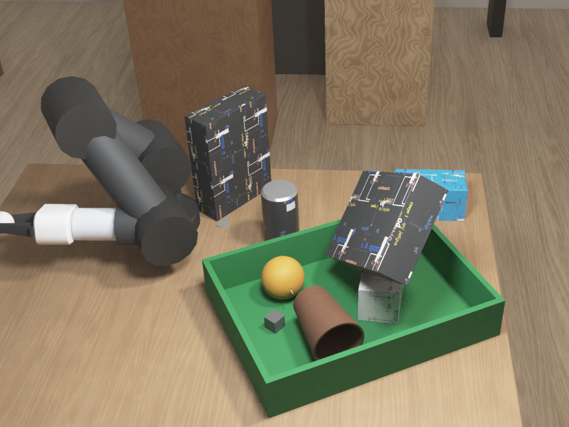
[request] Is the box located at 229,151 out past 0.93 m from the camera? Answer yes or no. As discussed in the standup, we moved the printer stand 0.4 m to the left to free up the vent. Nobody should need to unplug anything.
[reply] Yes.
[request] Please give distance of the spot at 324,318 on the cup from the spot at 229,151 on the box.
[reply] Approximately 0.43 m.
